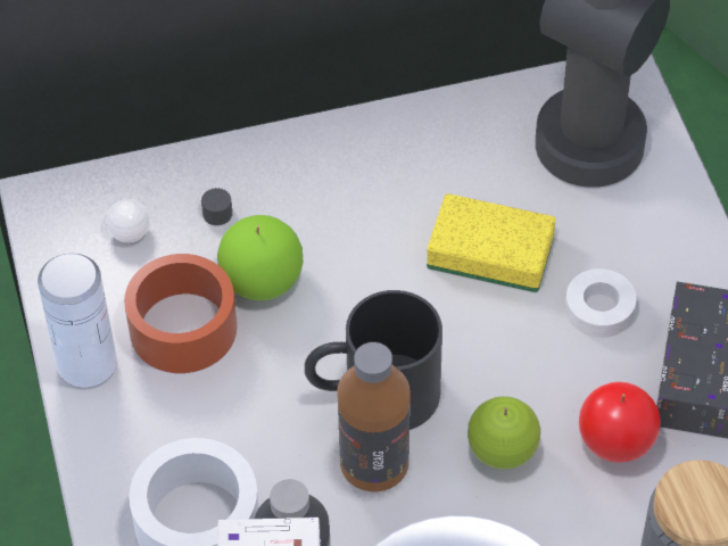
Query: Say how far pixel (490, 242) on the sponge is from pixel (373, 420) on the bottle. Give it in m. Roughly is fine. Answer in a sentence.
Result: From pixel (490, 242) on the sponge to pixel (373, 420) on the bottle it is 0.3 m.
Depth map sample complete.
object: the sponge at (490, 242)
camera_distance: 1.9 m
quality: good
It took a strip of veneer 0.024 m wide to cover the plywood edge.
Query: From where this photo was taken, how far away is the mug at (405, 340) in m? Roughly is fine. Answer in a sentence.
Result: The range from the camera to the mug at (405, 340) is 1.8 m.
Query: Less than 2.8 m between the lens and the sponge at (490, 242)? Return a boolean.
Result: true
